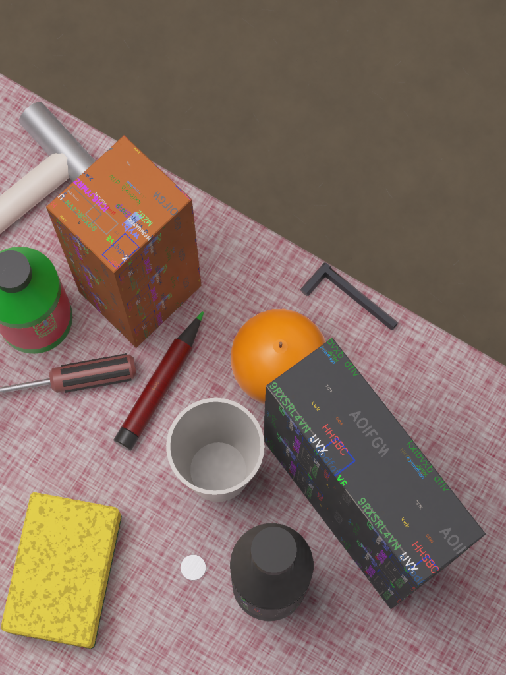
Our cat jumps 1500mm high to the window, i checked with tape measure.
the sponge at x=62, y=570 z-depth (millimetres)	1156
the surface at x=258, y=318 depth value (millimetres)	1181
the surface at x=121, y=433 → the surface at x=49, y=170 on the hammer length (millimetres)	235
